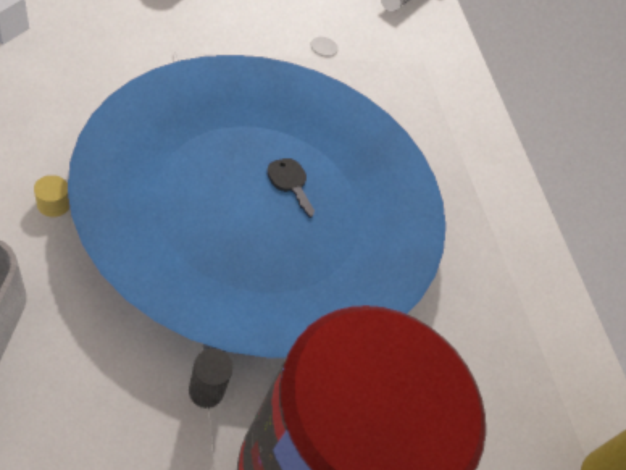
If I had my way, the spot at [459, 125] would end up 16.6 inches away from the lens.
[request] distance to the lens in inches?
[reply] Around 18.9 inches.
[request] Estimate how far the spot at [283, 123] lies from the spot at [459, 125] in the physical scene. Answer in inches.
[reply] 5.6 inches or so.
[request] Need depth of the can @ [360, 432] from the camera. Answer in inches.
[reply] The depth is 7.9 inches.
